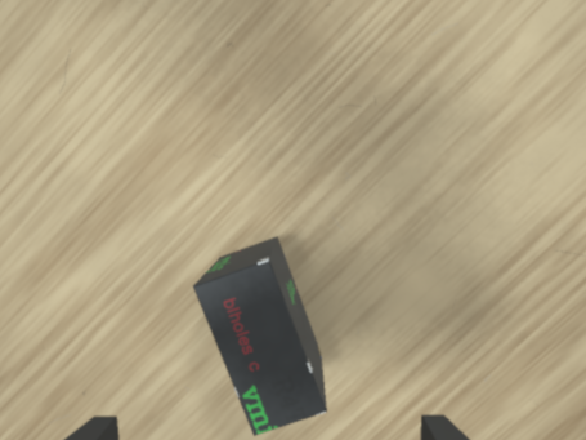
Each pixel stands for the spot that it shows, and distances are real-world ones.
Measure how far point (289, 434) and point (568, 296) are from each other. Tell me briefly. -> Somewhere around 21.5 centimeters.
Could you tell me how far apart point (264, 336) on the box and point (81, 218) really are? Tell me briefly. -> 16.1 centimeters
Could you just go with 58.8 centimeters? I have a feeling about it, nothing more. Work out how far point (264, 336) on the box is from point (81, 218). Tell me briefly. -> Just about 16.1 centimeters.
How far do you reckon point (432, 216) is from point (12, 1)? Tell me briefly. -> It's about 29.9 centimeters.
